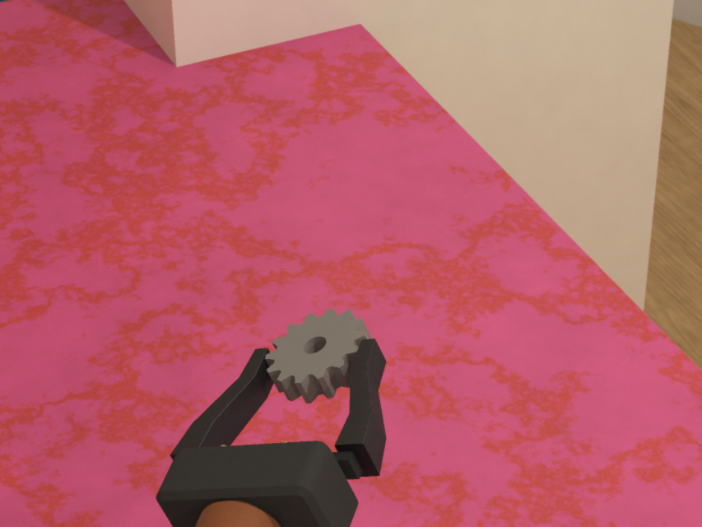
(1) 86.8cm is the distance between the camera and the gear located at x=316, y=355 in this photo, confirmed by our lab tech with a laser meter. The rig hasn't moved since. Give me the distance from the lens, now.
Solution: 86.8cm
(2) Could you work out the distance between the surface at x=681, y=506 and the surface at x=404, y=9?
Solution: 54cm
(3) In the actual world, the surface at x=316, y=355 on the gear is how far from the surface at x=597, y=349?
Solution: 26.4cm
